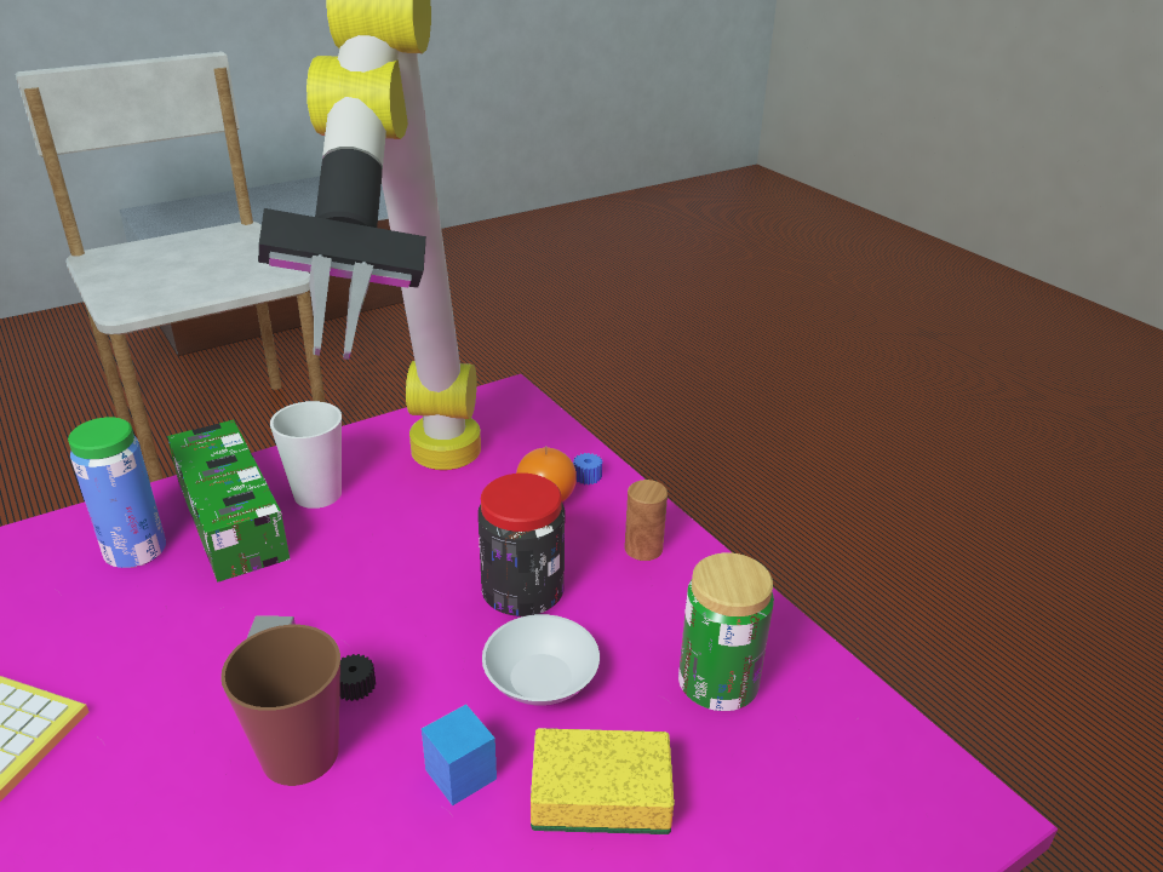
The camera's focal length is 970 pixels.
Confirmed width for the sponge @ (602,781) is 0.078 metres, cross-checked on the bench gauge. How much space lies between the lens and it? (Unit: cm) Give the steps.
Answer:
Real size = 7.8 cm (your figure)
Edges: (601, 832), (604, 731)
Apparent size = sqrt((604 - 601)^2 + (832 - 731)^2) = 101 px
Depth = focal length * real size / apparent size = 970 * 7.8 / 101 = 74.9 cm
